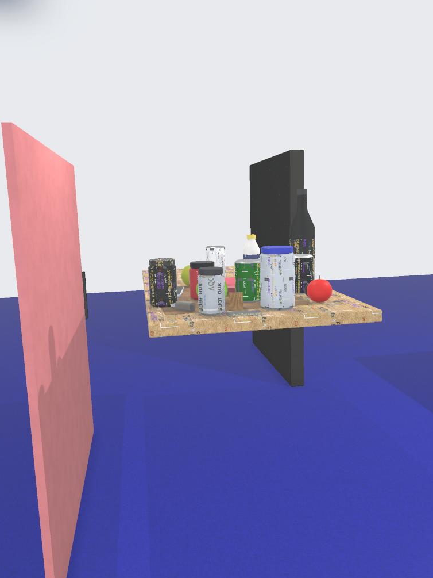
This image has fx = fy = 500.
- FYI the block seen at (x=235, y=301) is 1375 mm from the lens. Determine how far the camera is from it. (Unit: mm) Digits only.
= 1375
